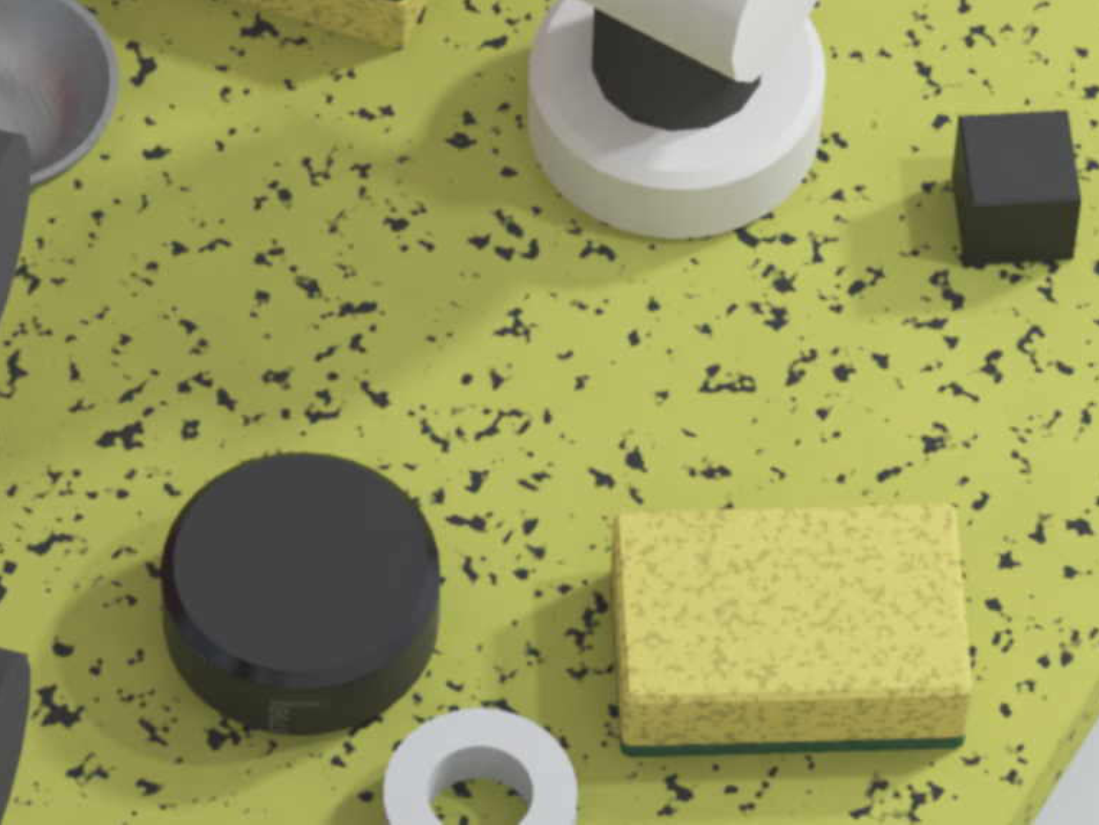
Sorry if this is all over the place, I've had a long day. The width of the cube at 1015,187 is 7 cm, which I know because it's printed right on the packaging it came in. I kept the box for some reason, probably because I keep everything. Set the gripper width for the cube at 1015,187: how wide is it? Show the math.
Real span ~ 7.0 cm (from the question)
Answer: 7.0 cm
